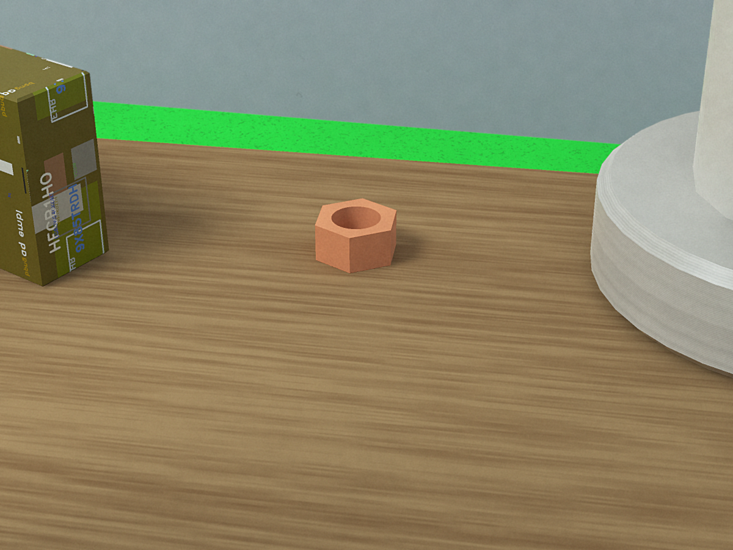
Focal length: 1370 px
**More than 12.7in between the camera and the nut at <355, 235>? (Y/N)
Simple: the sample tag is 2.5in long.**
Y

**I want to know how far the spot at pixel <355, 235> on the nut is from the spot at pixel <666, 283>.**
4.2in

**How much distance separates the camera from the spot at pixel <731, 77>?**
15.8in

